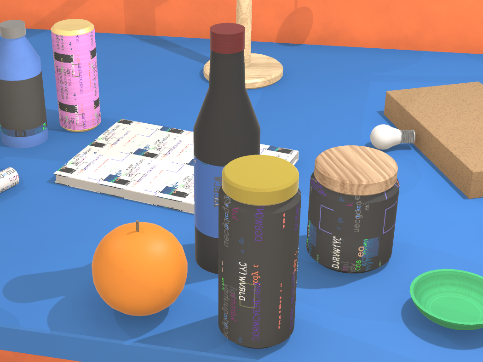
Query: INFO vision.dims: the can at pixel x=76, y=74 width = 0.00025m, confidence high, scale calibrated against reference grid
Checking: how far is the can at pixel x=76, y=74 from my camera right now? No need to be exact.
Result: 1.06m
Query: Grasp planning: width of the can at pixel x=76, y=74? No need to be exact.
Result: 0.00025m can't be right. It looks like about 0.05m.
